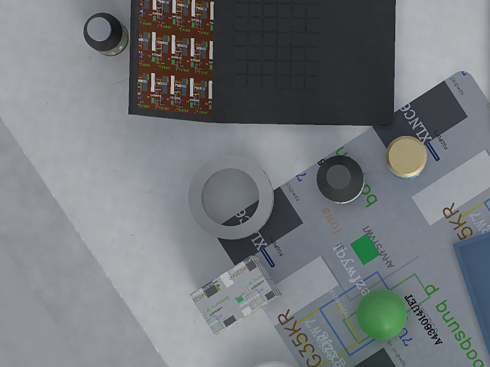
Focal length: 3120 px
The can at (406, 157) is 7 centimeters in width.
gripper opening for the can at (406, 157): 7 centimeters
